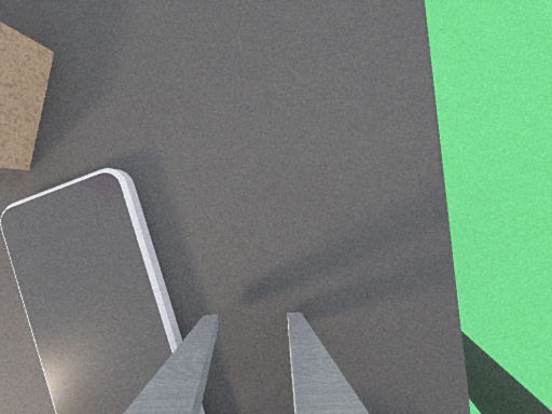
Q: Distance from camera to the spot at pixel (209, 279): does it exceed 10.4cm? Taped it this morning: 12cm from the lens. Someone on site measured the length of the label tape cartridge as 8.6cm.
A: yes
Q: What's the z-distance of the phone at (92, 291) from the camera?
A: Measured from the camera, the phone at (92, 291) is 12cm away.
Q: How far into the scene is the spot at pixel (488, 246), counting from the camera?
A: The camera is separated from the spot at pixel (488, 246) by 83.7cm.
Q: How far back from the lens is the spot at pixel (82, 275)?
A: The spot at pixel (82, 275) sits 12cm from the camera.
